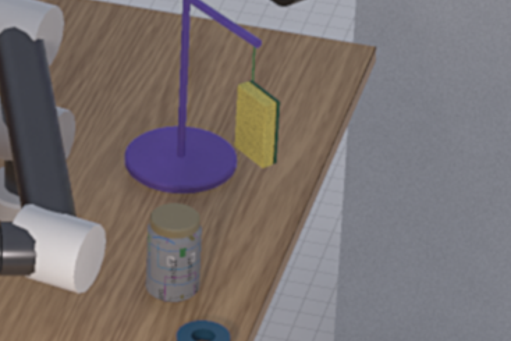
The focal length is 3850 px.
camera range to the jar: 5.06 meters
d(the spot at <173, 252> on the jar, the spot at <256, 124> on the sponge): 0.22 meters
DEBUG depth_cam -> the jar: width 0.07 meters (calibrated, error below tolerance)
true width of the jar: 0.07 meters
